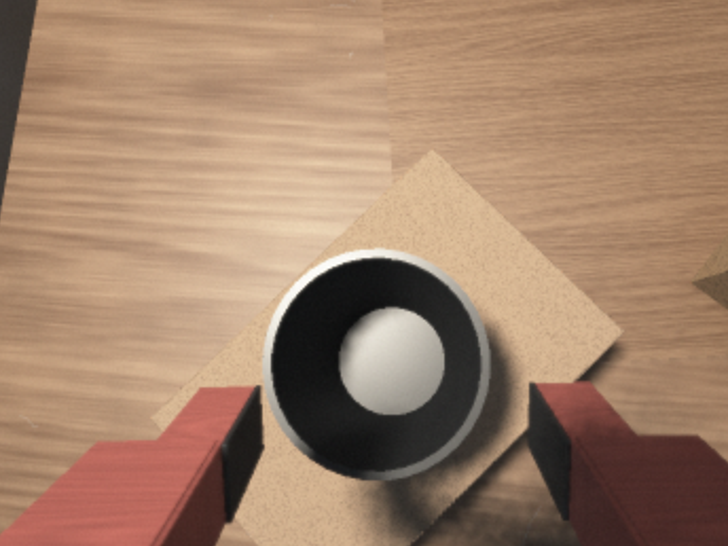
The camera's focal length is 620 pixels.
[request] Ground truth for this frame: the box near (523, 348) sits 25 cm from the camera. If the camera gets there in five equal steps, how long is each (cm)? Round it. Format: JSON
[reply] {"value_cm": 5}
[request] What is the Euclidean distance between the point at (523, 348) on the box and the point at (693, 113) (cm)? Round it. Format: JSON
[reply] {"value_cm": 16}
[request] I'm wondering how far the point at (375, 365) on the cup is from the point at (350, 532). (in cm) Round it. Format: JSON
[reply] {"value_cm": 7}
